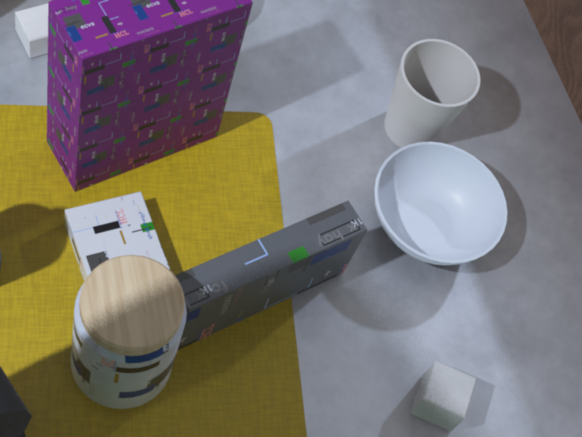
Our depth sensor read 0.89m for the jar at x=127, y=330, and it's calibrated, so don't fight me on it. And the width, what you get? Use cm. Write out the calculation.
Depth ≈ 89.0 cm (from the question)
Endpoints: (73, 316), (178, 347)
Span in pixels = √((178 - 73)² + (347 - 316)²) = 109 px
Focal length ≈ 1060 px
Real span = depth · span in pixels / focal length = 89.0 · 109 / 1060 = 9.2 cm
